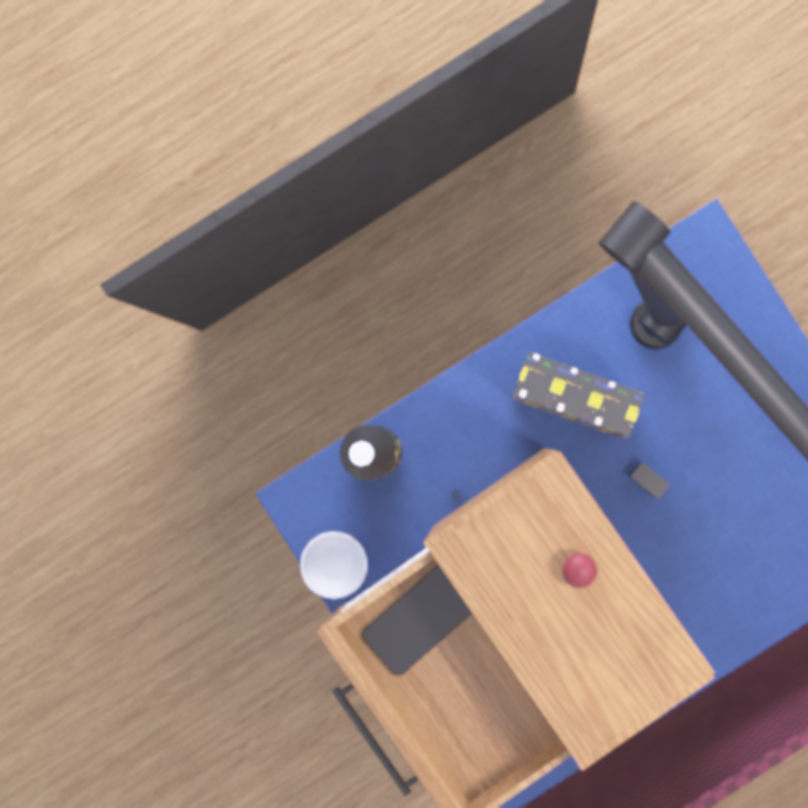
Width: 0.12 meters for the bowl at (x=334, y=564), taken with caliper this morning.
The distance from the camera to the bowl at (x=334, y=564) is 3.34 meters.
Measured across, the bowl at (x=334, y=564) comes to 0.12 meters.
